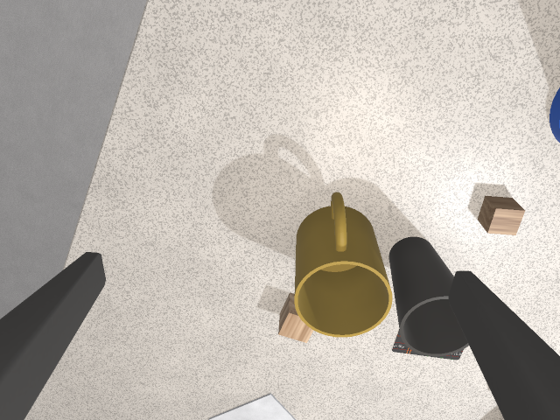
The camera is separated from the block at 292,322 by 46 centimetres.
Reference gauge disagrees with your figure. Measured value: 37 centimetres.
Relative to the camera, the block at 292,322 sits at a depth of 37 centimetres.
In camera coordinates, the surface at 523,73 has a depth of 29 centimetres.
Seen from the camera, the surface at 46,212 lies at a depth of 106 centimetres.
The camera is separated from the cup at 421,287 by 29 centimetres.
